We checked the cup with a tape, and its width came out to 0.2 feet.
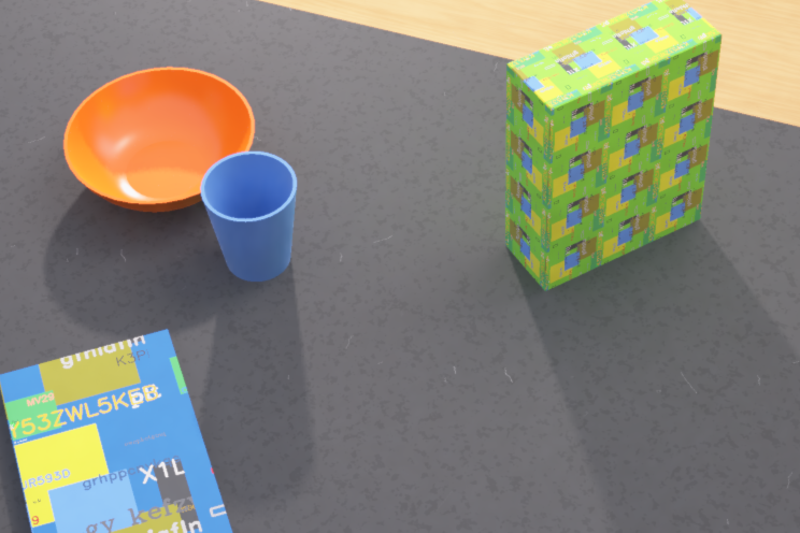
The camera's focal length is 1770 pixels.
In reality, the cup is 0.2 feet wide.
